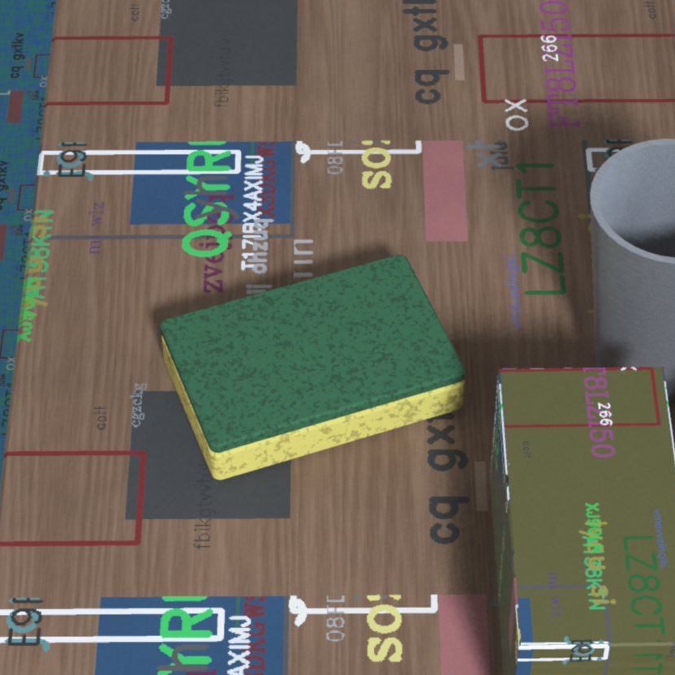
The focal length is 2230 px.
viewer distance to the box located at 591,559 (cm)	79
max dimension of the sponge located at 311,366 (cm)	11.2
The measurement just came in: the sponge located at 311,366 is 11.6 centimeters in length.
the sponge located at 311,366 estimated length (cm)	11.6
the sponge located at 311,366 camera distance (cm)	94
